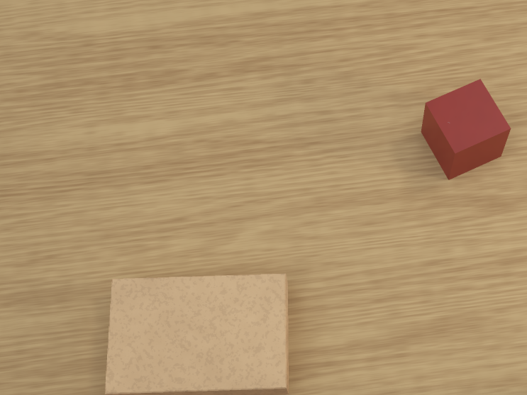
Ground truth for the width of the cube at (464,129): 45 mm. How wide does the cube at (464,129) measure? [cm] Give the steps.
Real size = 4.5 cm (from the question)
No estimate is needed, so the answer is 4.5 cm.
